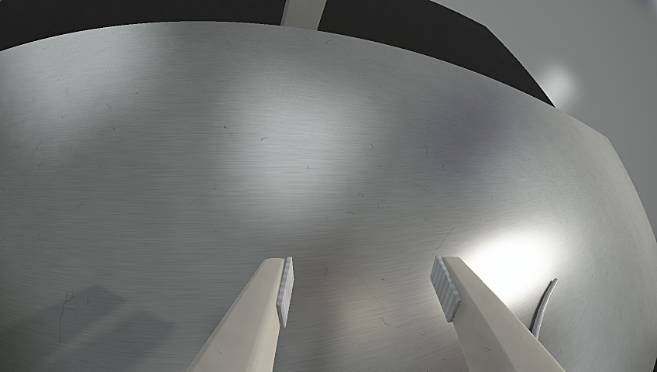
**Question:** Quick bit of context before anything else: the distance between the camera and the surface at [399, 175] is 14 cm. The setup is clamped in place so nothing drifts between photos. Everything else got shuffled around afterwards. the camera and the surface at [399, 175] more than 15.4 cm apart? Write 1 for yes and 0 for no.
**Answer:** 0

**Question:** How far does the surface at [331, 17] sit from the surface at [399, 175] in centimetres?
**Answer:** 201.4 cm

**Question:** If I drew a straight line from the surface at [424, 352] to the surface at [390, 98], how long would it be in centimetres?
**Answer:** 14.9 cm

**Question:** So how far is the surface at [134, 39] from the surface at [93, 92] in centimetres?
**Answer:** 5.9 cm

